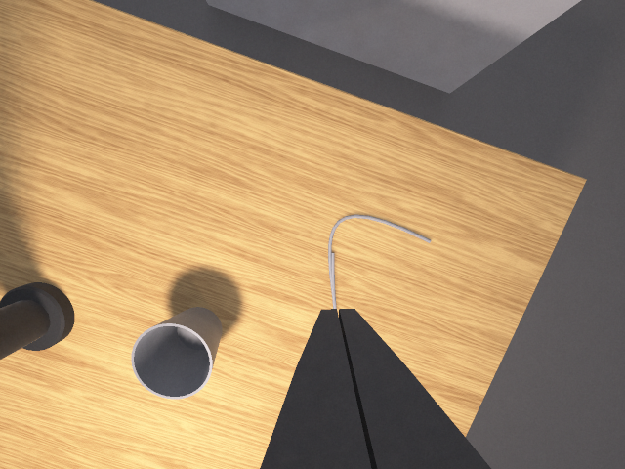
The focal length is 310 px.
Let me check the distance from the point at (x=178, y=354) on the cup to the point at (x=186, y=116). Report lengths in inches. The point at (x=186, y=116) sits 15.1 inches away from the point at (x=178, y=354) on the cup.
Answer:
15.1 inches
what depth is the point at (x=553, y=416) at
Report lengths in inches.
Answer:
61.6 inches
